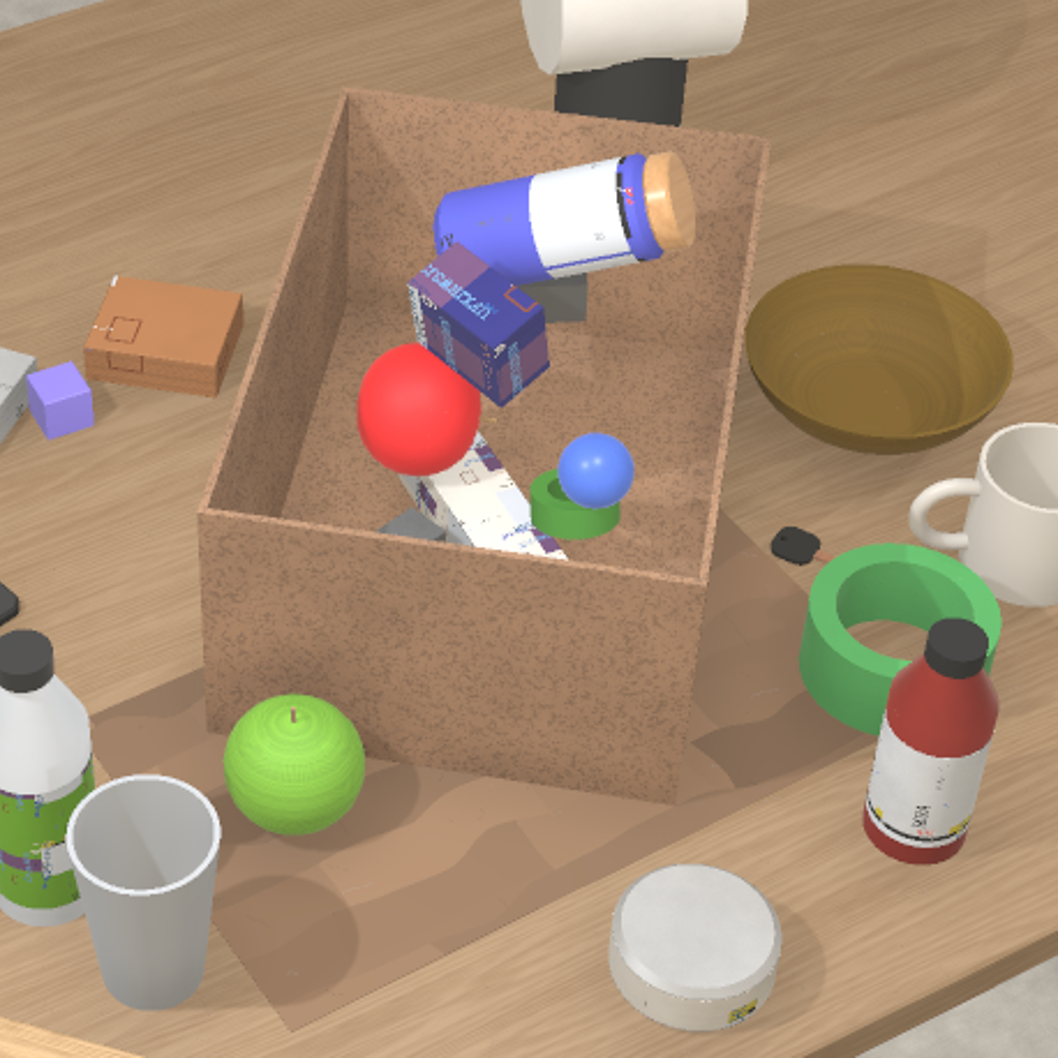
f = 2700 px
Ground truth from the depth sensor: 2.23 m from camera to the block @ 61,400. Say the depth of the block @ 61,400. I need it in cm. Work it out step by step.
Distance = 223.0 cm (given)
So the depth is 223.0 cm.
